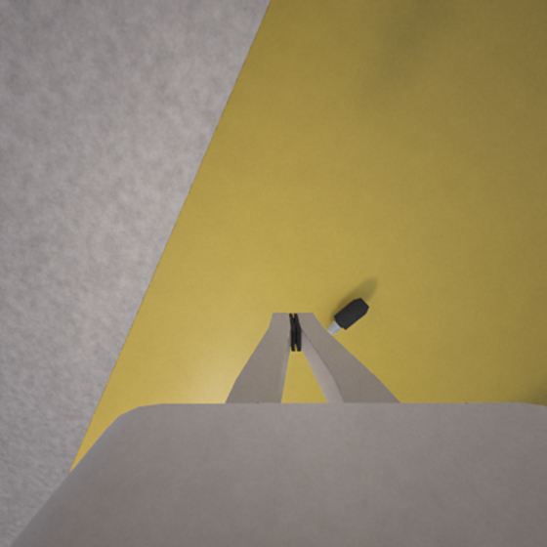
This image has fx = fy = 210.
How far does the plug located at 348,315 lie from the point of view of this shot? 7.7 inches.
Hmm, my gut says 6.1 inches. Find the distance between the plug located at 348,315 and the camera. 7.7 inches.
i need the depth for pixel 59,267 47.9 inches.
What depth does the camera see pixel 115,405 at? 10.4 inches.
